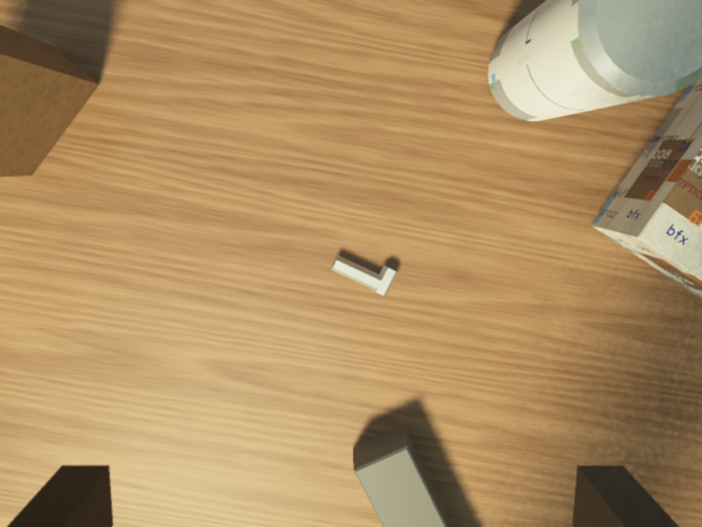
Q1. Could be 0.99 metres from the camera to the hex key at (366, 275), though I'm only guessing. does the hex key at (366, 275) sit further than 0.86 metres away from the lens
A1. no

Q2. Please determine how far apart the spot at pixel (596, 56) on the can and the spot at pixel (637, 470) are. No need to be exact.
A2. about 0.28 metres

